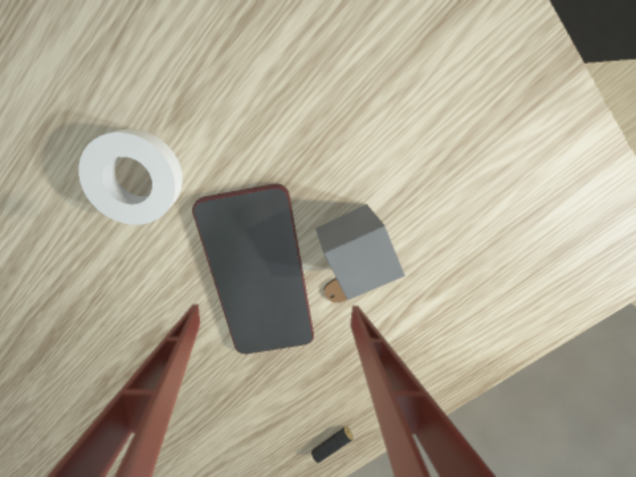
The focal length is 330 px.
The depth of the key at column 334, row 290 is 27.7 centimetres.
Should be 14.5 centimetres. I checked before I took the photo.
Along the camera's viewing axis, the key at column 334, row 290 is 14.5 centimetres out.
